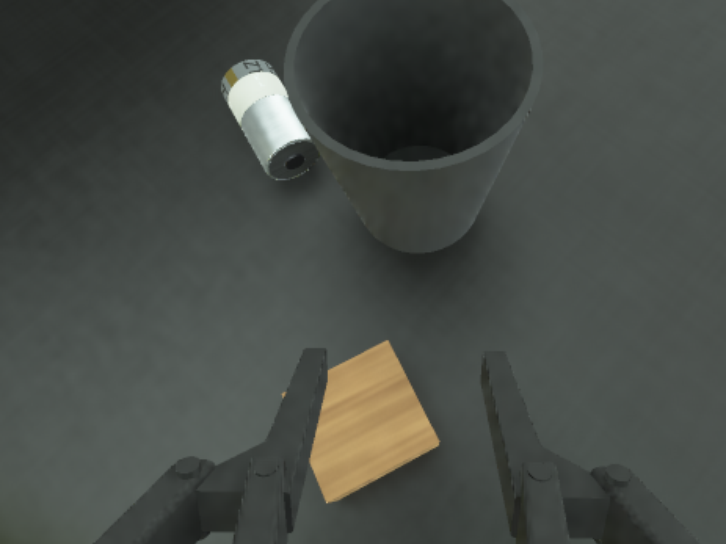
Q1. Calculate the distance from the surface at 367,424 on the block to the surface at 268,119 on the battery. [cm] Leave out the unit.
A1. 13

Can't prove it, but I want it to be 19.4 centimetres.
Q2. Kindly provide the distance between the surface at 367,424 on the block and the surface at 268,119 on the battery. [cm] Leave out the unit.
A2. 13

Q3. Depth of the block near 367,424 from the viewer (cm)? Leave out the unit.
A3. 19.1

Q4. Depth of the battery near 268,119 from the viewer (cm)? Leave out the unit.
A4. 23.6

